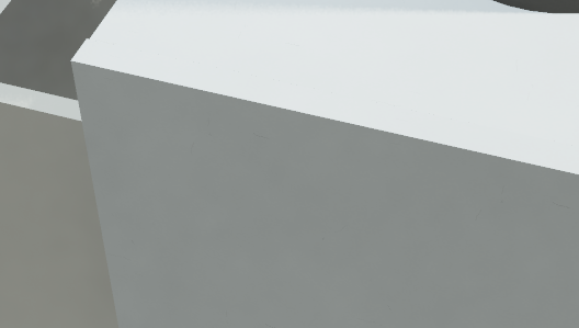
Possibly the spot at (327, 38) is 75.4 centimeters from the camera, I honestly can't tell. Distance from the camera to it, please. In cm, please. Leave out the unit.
38.6
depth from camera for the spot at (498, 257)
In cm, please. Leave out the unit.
37.6
